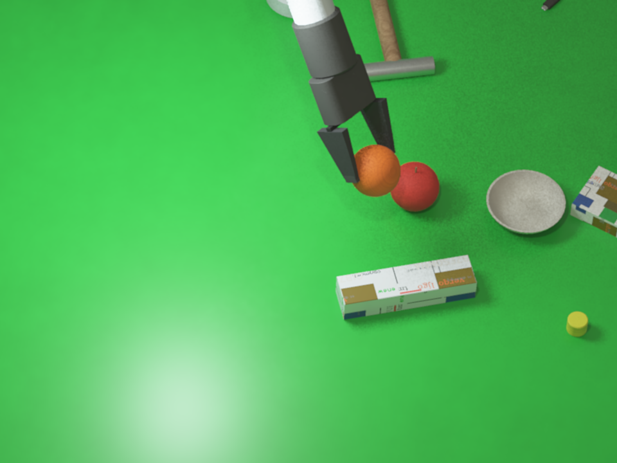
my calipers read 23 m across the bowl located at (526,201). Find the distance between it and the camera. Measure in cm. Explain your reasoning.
23 m can't be right, so I'll go by the picture.
Actual span ≈ 10.9 cm
Endpoints: (486, 201), (565, 201)
Span in the image = 565 - 486 = 79 px
Focal length ≈ 3030 px
Distance = focal length × actual span / span in the image = 3030 × 10.9 / 79 = 418.1 cm
